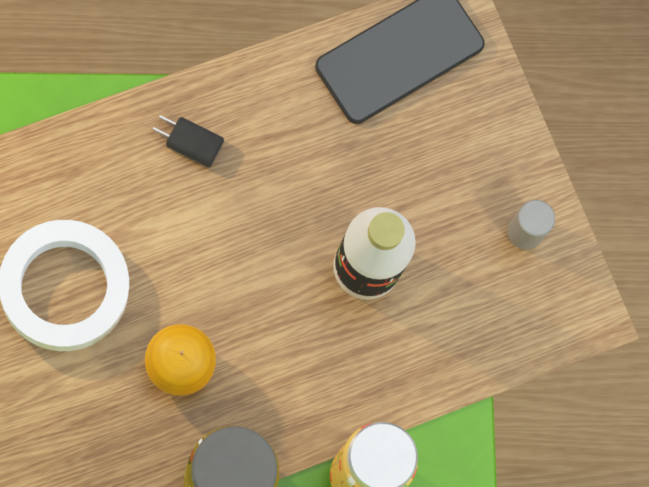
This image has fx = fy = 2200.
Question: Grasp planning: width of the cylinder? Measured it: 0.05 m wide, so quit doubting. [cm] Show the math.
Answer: Actual span = 5.0 cm, as given
There's nothing to calculate: the width is 5.0 cm.
